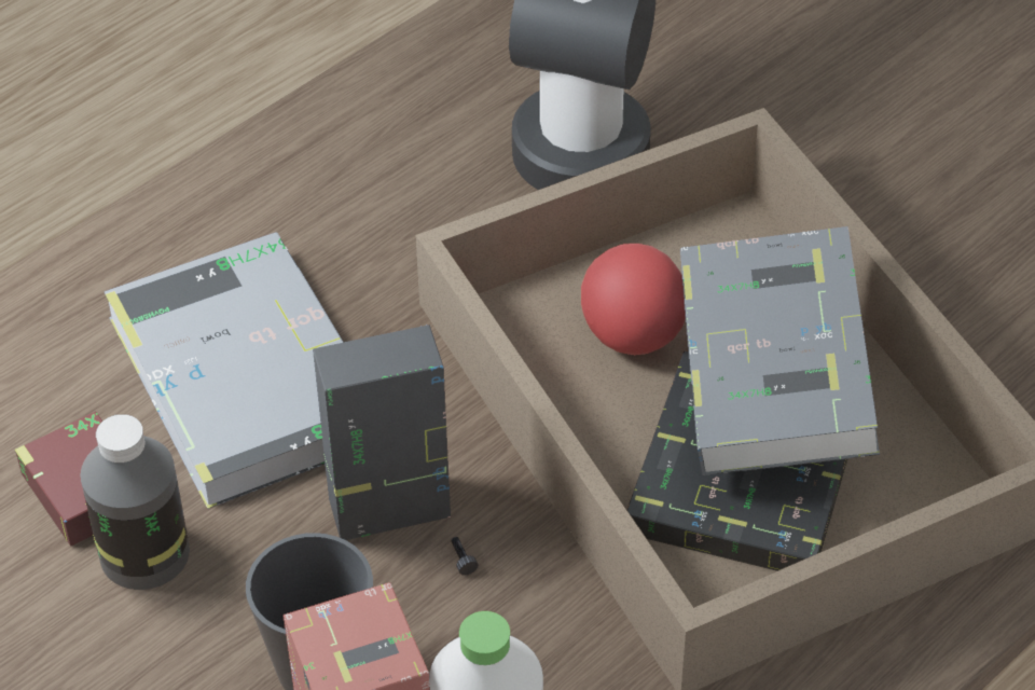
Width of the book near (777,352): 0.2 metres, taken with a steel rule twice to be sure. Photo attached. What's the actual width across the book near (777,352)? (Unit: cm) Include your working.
True size = 20.0 cm (as stated)
So the width is 20.0 cm.
